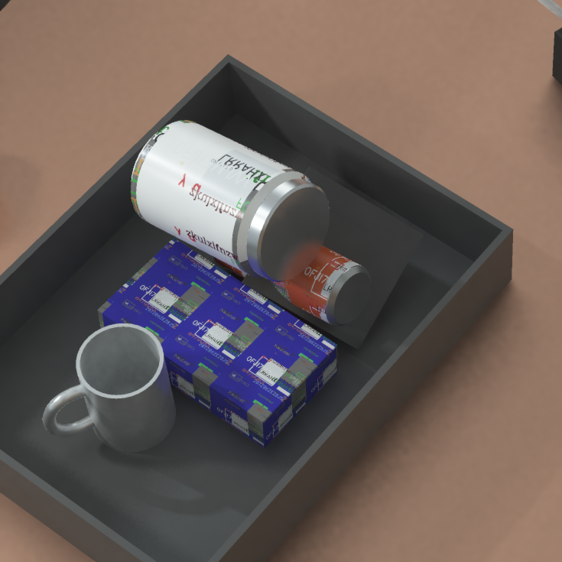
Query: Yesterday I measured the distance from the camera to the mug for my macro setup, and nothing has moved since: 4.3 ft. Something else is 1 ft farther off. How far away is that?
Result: 5.3 ft
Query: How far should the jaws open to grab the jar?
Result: 0.2 ft
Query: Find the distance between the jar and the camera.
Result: 4.1 ft
